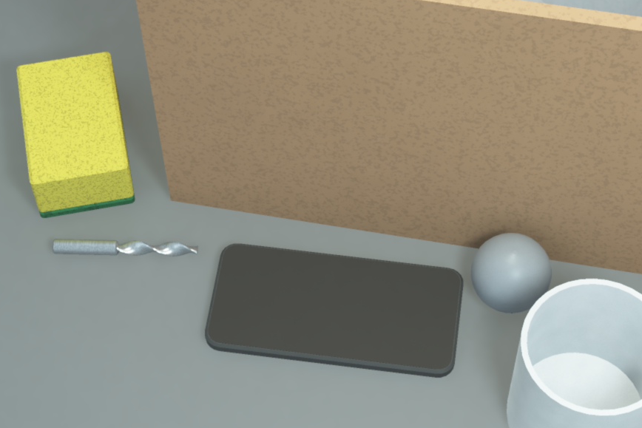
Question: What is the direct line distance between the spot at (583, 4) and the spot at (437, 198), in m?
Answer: Roughly 0.155 m.

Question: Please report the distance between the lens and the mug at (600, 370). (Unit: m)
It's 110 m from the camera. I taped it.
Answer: I think there's been a mix-up: it looks like 0.887 m, not 110 m.

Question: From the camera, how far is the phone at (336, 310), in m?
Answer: 0.905 m or so.

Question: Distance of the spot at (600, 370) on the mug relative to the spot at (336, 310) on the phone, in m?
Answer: My estimate is 0.154 m.

